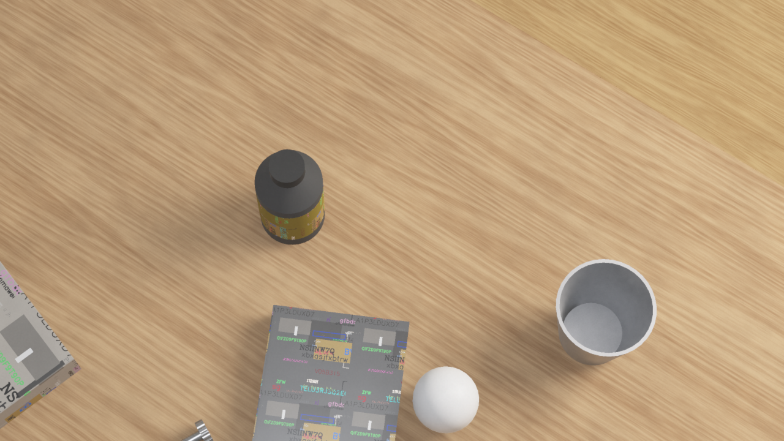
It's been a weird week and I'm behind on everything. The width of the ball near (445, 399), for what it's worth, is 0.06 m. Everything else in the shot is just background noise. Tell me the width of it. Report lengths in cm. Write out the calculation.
Actual span = 6.0 cm (from the question)
So the width is 6.0 cm.
